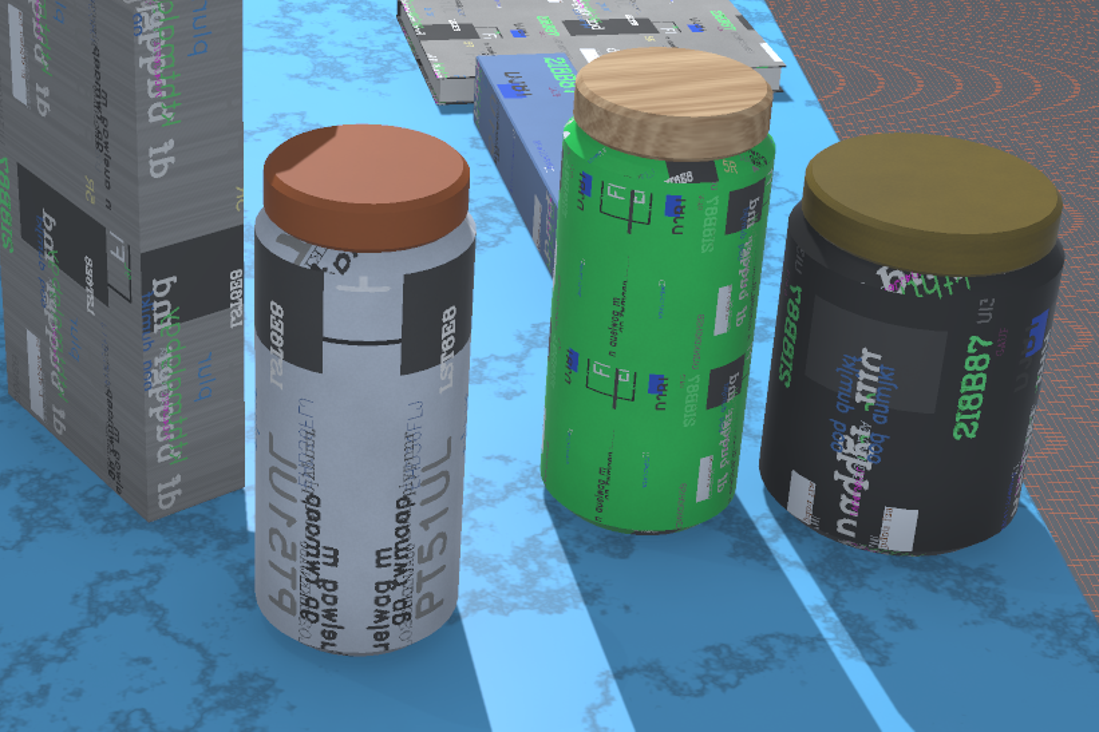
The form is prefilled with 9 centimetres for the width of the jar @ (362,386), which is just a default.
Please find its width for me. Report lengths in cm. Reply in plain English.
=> The jar @ (362,386): about 6.2 cm.
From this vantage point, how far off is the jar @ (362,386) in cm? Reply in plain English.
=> Somewhere near 58.5 cm.
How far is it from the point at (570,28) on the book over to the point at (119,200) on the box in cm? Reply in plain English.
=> About 47.7 cm apart.
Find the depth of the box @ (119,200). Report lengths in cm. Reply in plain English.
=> 65.1 cm from the camera.
